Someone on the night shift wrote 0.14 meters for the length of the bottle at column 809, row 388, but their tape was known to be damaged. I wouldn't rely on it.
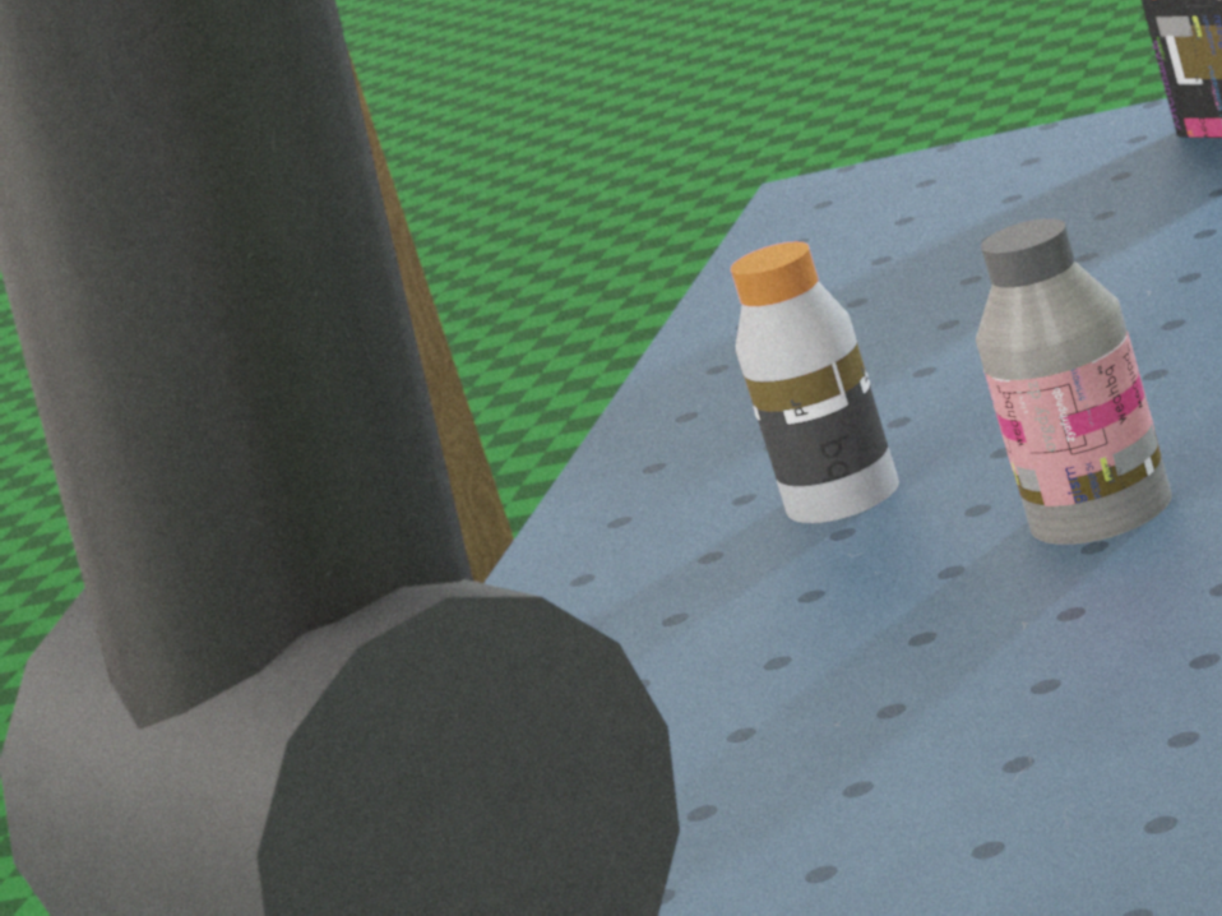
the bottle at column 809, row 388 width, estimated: 0.04 meters
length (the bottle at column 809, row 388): 0.1 meters
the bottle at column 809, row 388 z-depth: 1.32 meters
